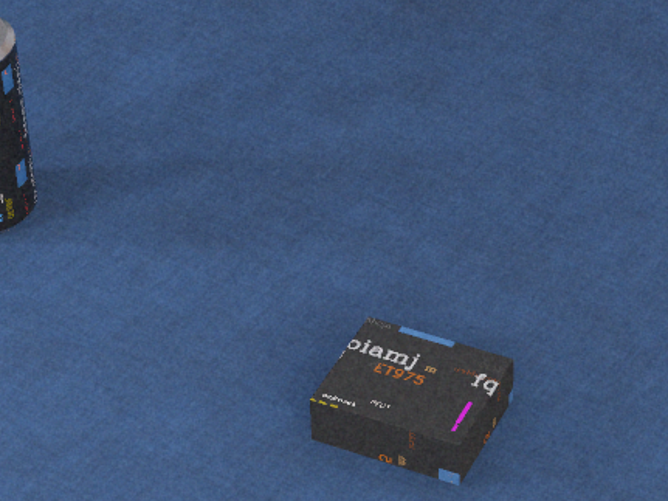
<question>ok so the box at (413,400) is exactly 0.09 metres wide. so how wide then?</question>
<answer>0.09 metres</answer>
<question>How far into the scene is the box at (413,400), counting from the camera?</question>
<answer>Depth: 1.24 metres.</answer>
